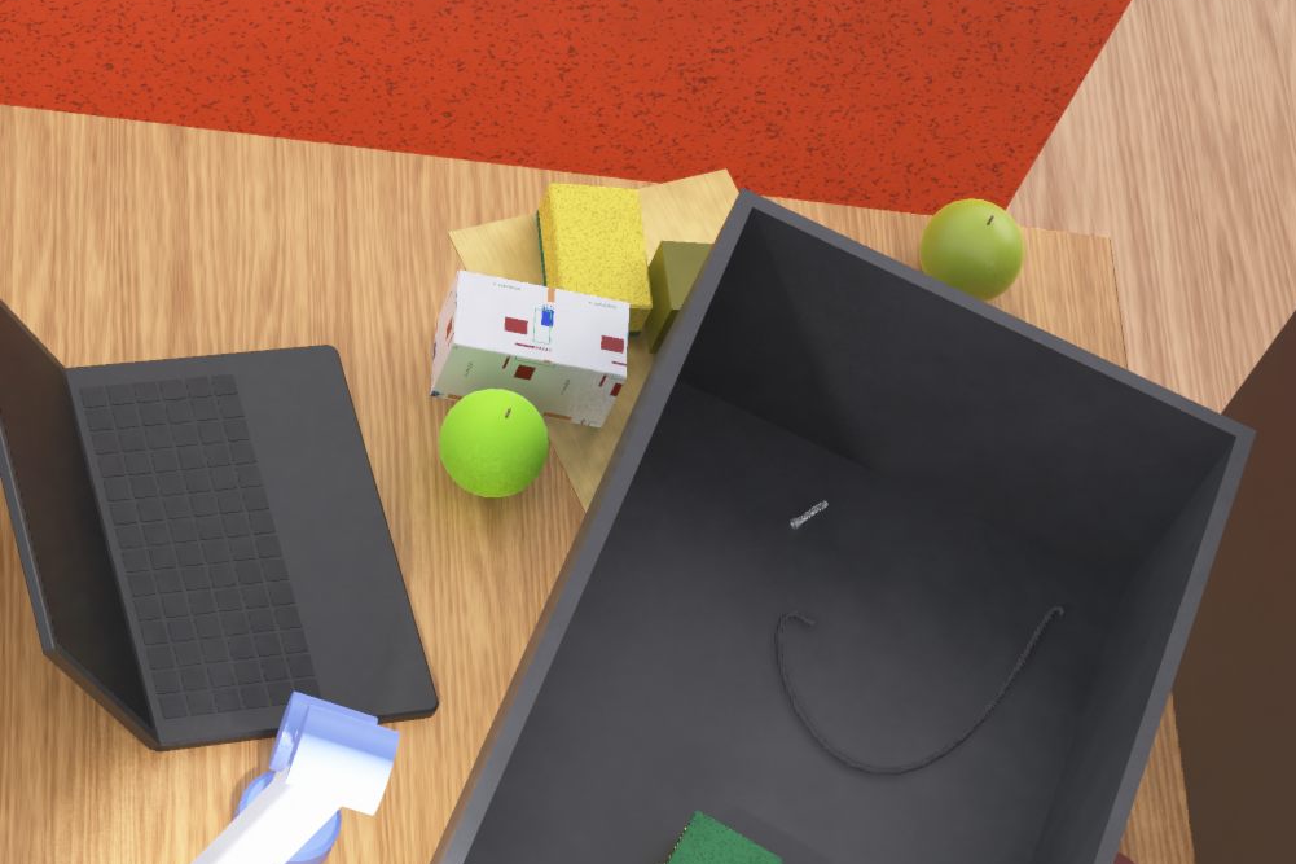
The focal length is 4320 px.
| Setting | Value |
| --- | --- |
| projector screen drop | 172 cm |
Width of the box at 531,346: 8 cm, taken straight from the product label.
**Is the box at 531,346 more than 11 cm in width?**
No

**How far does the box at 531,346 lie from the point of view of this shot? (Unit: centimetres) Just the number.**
308

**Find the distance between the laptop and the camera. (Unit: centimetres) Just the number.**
298

